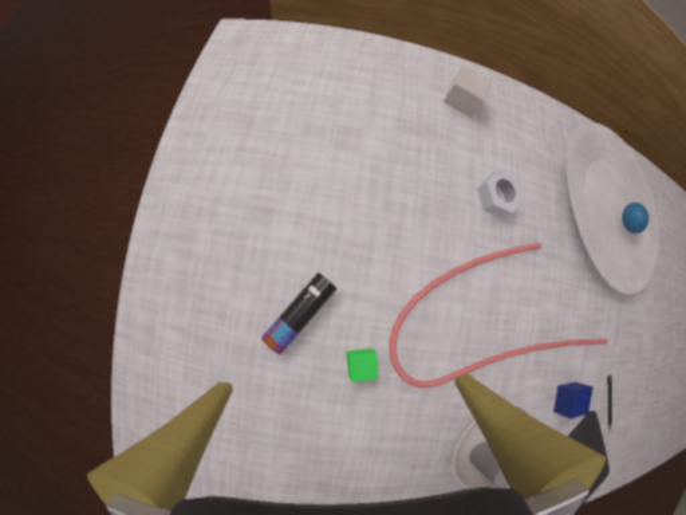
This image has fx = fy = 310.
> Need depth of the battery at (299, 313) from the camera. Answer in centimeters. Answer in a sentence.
It's 22.6 cm away.
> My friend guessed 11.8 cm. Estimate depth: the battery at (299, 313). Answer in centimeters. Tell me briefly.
22.6 cm.
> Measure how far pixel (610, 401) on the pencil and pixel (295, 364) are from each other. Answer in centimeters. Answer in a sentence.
I get 39.9 cm.
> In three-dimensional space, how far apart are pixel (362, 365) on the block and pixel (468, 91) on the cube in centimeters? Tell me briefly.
Approximately 27 cm.
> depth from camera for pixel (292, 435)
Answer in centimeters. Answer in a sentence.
I'd estimate 23.2 cm.
